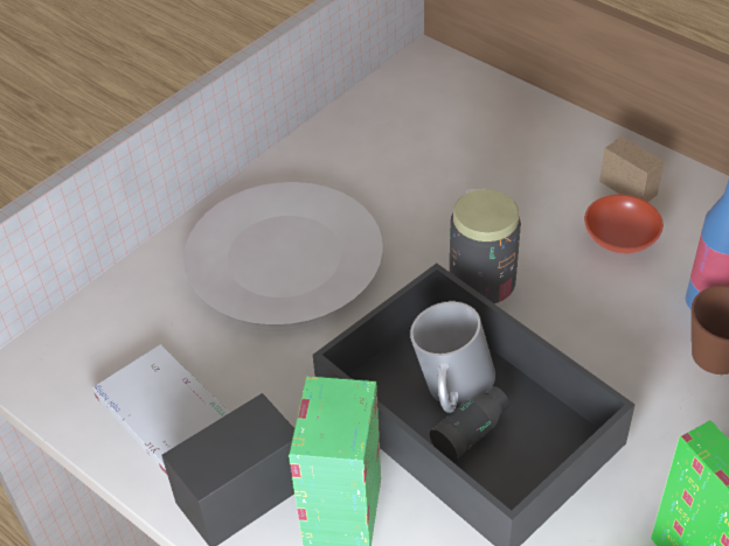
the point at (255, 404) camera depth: 121.3 cm
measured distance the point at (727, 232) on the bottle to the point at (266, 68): 65.1 cm
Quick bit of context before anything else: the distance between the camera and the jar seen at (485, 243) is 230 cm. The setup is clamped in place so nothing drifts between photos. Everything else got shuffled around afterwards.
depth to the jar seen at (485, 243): 230 cm
